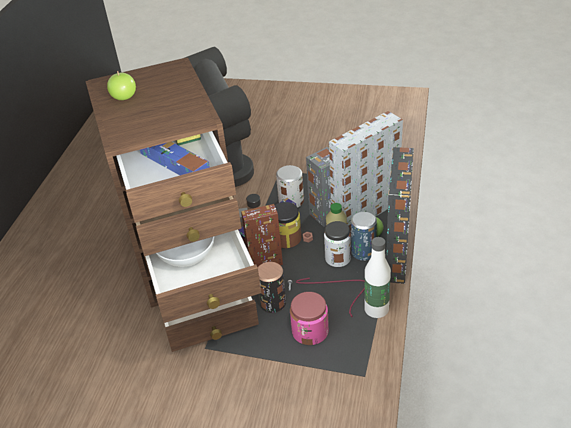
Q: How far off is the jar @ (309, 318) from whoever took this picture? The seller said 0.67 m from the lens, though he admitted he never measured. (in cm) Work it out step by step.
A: Actual size ~ 12.3 cm
Endpoints: (307, 291), (310, 344)
Size in the image = sqrt((310 - 307)**2 + (344 - 291)**2) = 53 px
Focal length ~ 700 px
Depth = focal length * actual size / size in the image = 700 * 12.3 / 53 = 162.5 cm
